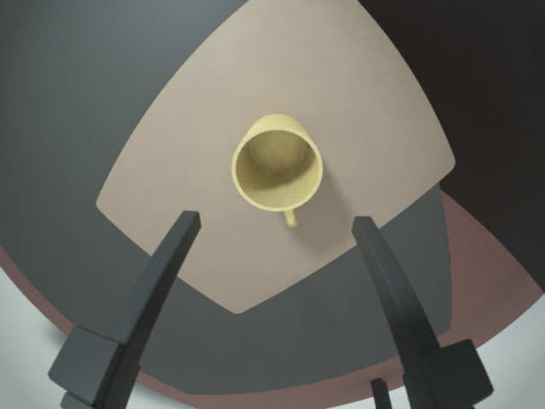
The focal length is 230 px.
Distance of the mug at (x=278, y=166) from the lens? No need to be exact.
25 centimetres
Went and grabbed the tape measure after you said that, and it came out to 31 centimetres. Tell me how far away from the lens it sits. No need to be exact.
31 centimetres
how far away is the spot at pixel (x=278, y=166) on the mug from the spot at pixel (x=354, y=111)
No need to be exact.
13 centimetres
